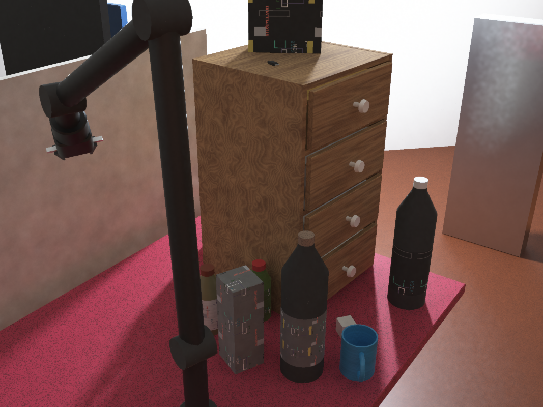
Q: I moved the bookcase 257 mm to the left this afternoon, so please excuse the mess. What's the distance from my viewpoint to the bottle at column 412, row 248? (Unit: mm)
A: ~1356 mm.
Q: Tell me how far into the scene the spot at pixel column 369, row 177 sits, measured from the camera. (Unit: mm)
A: ~1499 mm.
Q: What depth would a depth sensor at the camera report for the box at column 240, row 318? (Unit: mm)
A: ~1184 mm.
